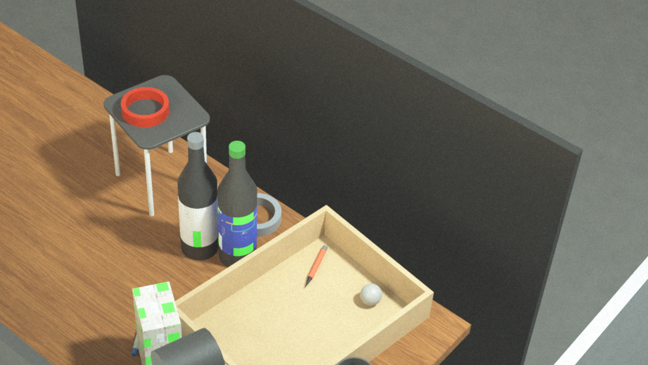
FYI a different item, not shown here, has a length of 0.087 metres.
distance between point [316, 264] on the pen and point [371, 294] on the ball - 0.14 metres.
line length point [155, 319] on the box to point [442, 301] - 0.95 metres.
